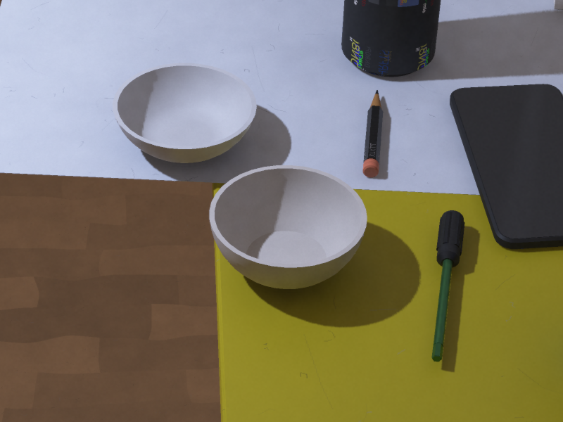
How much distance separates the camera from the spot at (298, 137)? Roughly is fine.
1.09 metres
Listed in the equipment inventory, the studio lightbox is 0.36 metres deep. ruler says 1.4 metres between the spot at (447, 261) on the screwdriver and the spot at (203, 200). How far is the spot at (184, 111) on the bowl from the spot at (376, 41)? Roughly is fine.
0.13 metres
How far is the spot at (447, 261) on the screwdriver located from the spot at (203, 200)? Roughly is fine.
1.4 metres
